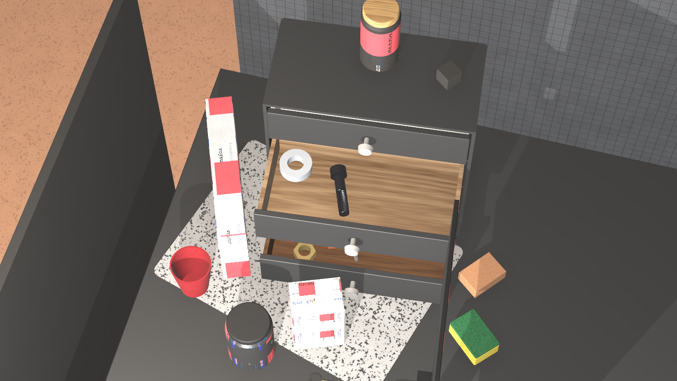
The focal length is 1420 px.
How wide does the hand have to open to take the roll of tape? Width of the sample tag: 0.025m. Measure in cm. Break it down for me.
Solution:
Distance from the camera ≈ 266.9 cm
Edge pixels: (279, 165), (312, 165)
Size in pixels = 312 - 279 = 33 px
True size = distance from the camera * size in pixels / focal length = 266.9 * 33 / 1420 = 6.2 cm
